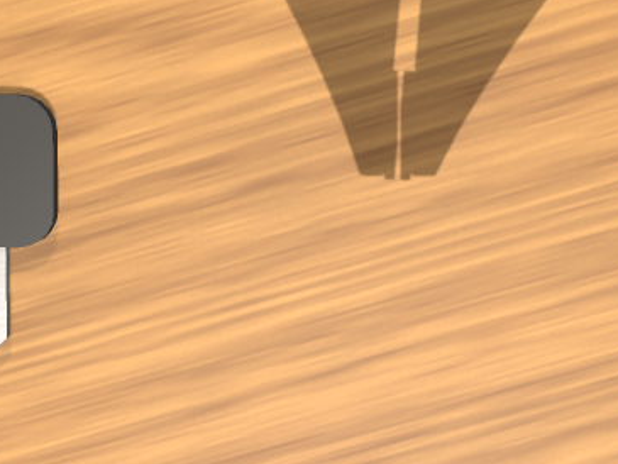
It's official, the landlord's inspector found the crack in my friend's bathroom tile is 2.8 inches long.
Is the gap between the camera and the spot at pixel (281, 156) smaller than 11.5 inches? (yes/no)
Yes
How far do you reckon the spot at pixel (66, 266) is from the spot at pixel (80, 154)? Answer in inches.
~0.8 inches
